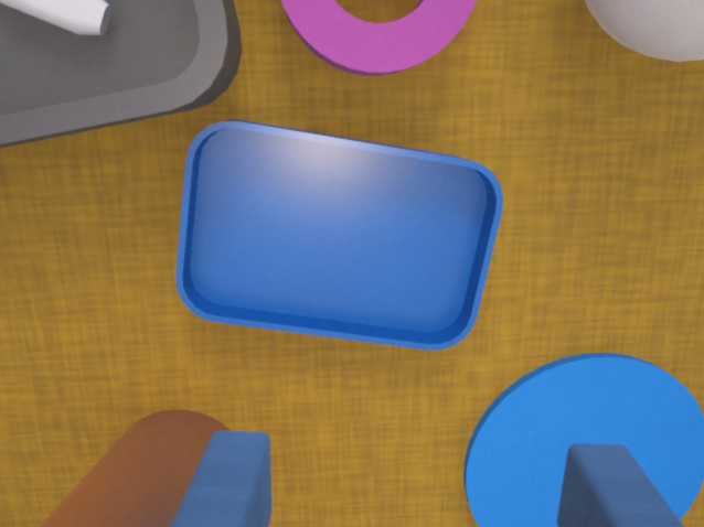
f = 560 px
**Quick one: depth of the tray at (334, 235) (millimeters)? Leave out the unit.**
188

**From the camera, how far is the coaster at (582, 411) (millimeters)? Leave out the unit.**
211

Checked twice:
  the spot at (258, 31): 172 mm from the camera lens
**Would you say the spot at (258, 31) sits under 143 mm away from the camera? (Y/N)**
N

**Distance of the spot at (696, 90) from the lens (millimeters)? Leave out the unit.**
184

